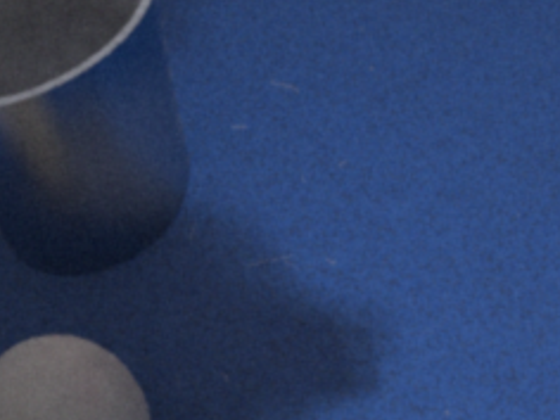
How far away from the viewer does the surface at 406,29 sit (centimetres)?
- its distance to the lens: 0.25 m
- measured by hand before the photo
25
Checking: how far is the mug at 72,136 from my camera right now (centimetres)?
15
